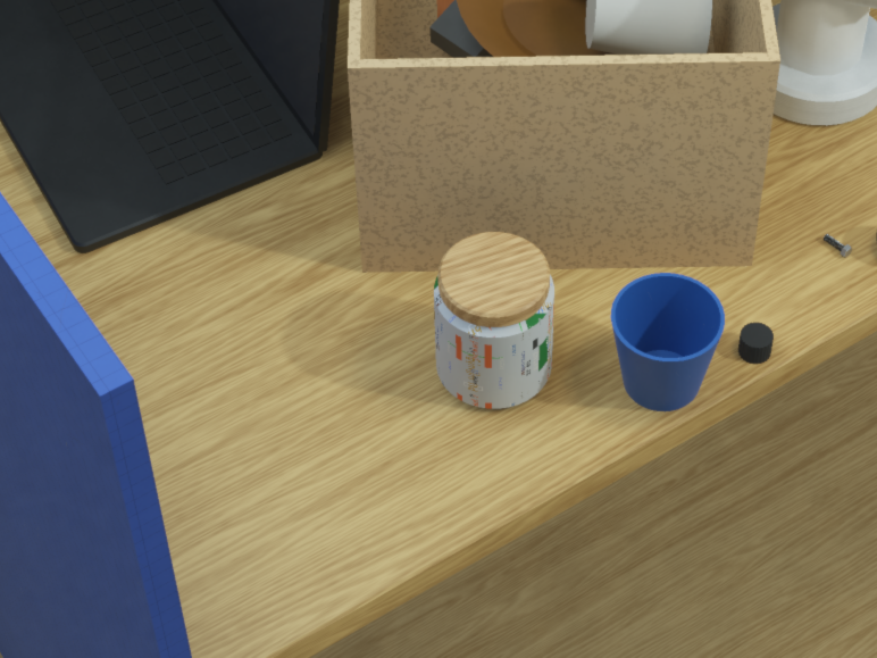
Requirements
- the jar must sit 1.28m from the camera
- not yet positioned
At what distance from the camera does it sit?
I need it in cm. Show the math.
Physical span ≈ 12.9 cm
Edges: (494, 232), (494, 408)
Span in pixels = 408 - 232 = 176 px
Focal length ≈ 2160 px
Depth = focal length * physical span / span in pixels = 2160 * 12.9 / 176 = 158.3 cm
